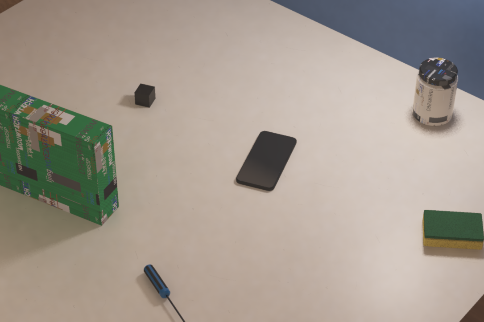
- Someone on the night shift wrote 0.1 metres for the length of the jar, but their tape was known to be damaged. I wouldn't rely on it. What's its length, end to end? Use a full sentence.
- The overall length of the jar works out to 0.13 metres.
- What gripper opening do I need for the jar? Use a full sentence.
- The span of the jar from edge to edge is 0.08 metres.
